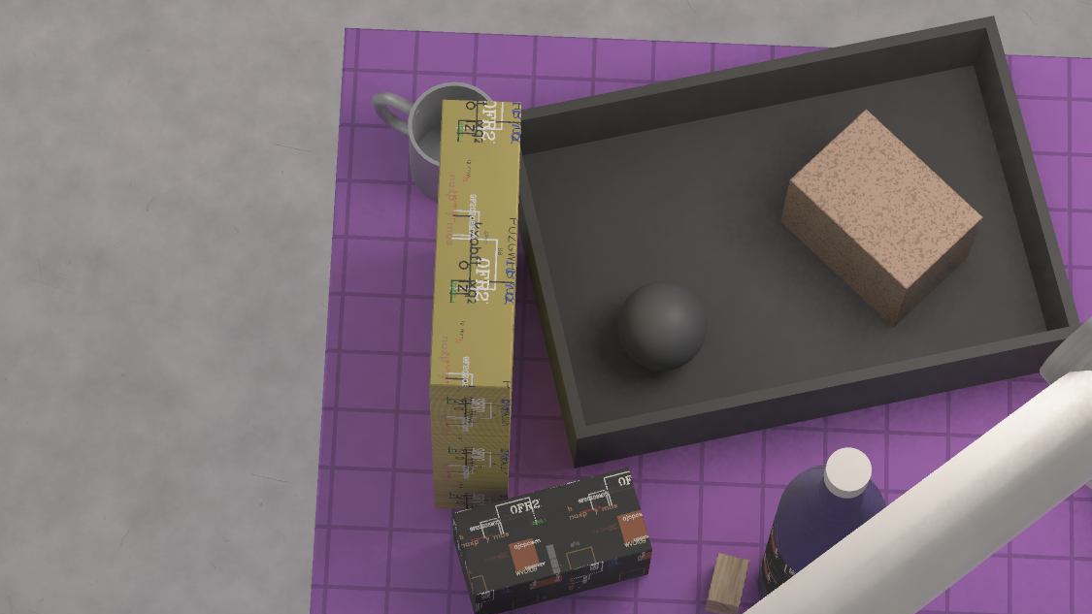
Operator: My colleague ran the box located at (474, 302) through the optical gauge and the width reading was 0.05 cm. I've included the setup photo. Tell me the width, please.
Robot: That 0.05 cm doesn't fit this picture. I'd estimate 0.05 m.
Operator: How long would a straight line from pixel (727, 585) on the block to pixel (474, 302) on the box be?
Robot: Around 0.35 m.
